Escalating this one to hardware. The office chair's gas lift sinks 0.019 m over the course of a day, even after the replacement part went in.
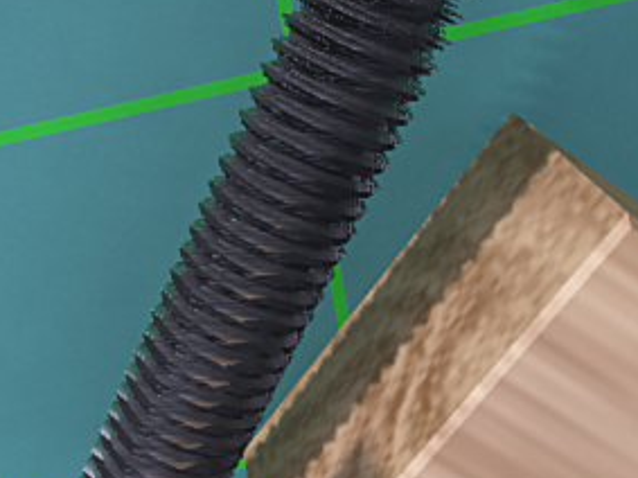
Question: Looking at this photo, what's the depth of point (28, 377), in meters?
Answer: 0.135 m

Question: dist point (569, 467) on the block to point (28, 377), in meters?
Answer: 0.064 m

